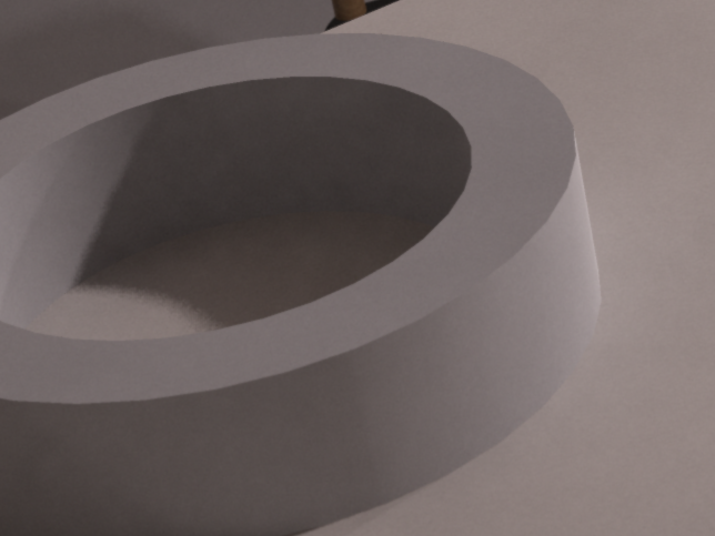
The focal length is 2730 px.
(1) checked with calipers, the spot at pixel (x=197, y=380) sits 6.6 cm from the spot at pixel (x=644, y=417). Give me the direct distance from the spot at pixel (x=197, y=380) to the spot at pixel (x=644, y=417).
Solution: 6.6 cm.
